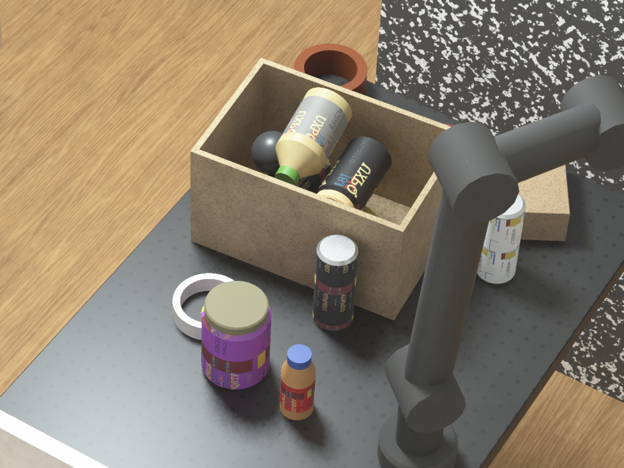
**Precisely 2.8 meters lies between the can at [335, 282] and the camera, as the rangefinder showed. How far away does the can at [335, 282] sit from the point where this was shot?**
2.8 meters.

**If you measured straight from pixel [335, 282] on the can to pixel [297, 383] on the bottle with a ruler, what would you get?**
0.15 meters.

